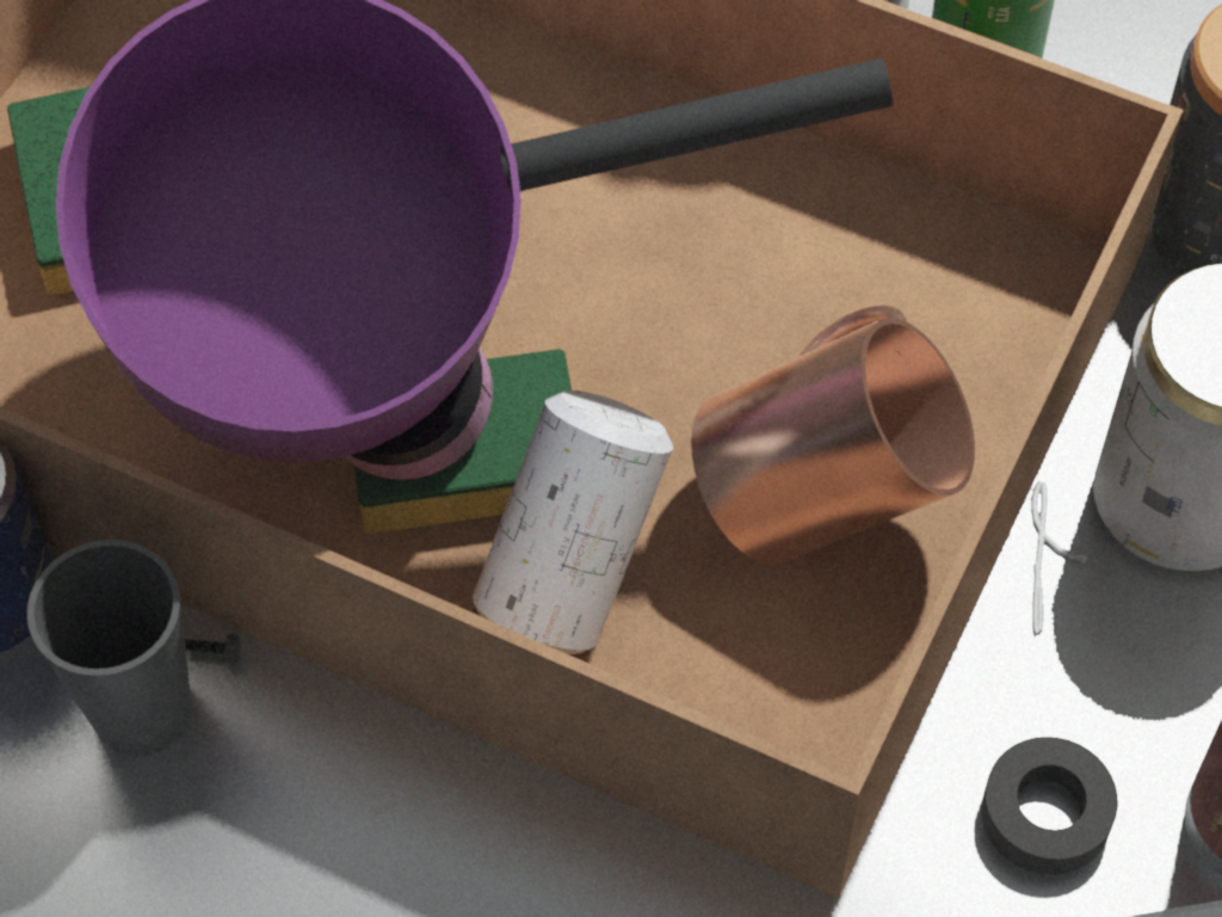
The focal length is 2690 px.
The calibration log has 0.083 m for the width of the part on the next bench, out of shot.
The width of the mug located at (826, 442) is 0.09 m.
